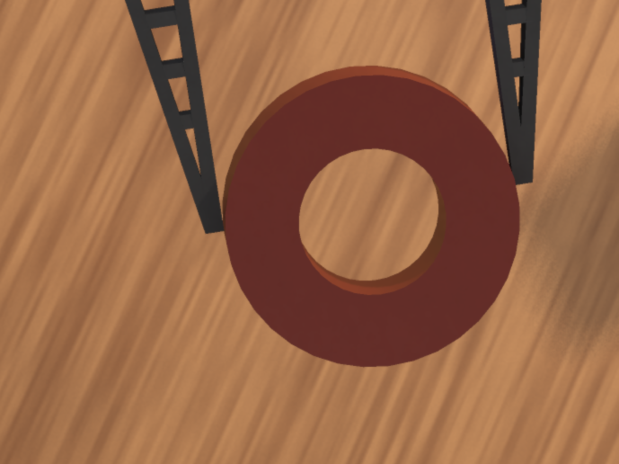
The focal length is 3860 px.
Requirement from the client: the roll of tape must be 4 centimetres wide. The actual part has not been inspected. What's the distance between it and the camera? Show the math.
Physical span ≈ 6.3 cm
Endpoints: (234, 270), (507, 161)
Span in the image = √((507 − 234)² + (270 − 161)²) = 294 px
Distance from the camera = focal length × physical span / span in the image = 3860 × 6.3 / 294 = 82.7 cm
